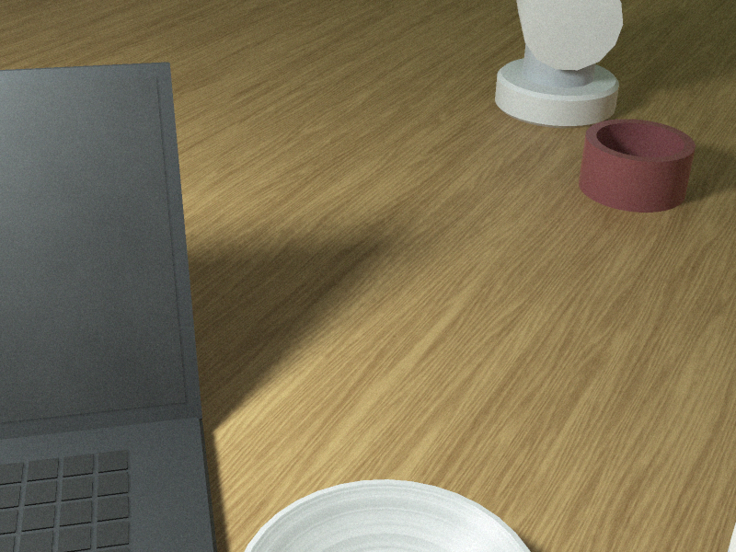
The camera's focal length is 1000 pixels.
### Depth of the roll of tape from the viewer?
85.5 centimeters

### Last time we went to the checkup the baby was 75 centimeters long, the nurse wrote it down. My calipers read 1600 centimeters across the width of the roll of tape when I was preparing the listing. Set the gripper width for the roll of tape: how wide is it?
About 9.1 centimeters, going by the photo. Is 1600 centimeters a typo?

